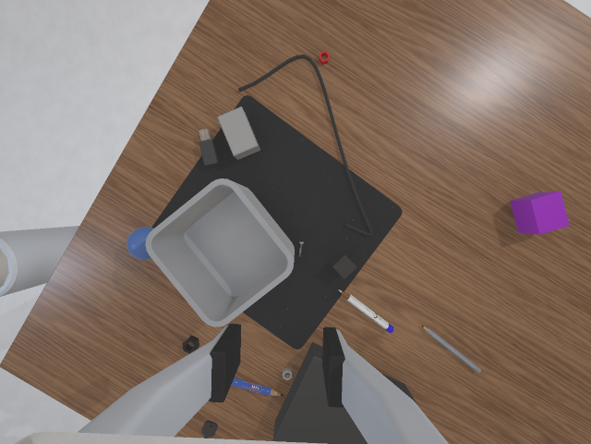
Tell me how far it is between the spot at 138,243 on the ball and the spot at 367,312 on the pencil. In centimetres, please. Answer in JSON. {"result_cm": 31}
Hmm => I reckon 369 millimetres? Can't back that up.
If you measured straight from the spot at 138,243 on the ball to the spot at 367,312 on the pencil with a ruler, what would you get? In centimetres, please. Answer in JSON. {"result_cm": 31}
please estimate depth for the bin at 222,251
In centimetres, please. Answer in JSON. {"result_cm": 34.5}
